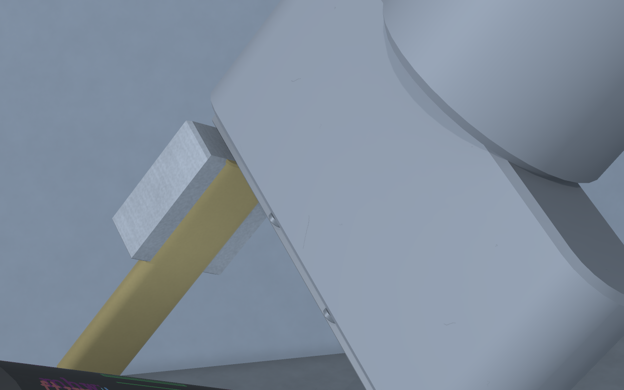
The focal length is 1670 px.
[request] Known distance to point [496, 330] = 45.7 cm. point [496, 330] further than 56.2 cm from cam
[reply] no
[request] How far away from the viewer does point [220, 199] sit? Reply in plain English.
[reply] The camera is 56.9 cm from point [220, 199].
